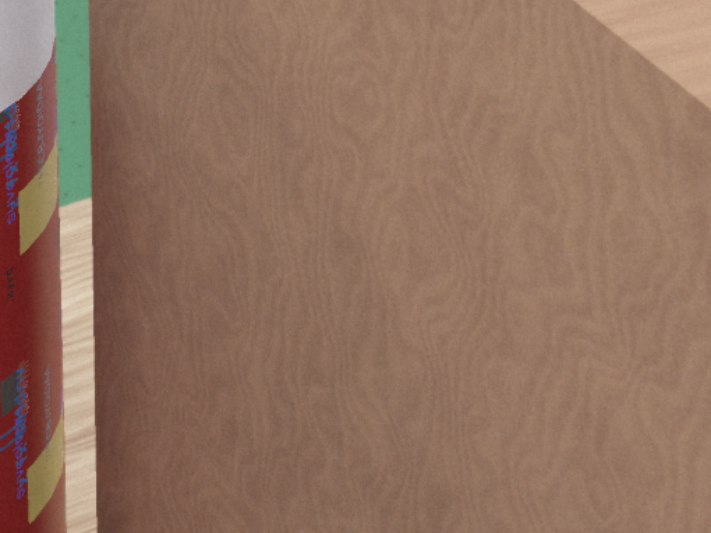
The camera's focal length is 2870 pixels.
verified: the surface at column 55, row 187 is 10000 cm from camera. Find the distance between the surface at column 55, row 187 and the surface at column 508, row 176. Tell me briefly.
Around 16.1 cm, point to point.
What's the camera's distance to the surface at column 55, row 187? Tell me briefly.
It looks closer to 51.8 cm, so I'd double-check that 10000 cm.
